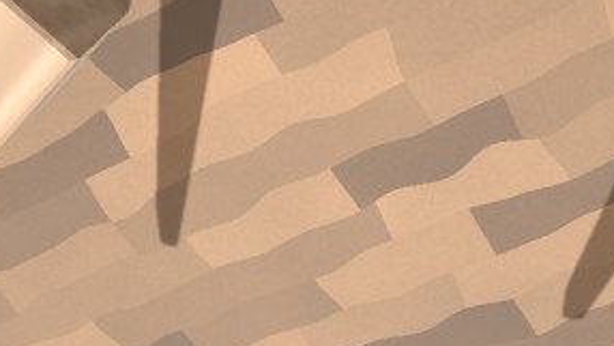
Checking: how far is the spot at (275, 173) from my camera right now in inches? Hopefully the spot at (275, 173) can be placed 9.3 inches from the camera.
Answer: 5.8 inches.
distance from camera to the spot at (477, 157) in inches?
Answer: 5.5 inches.
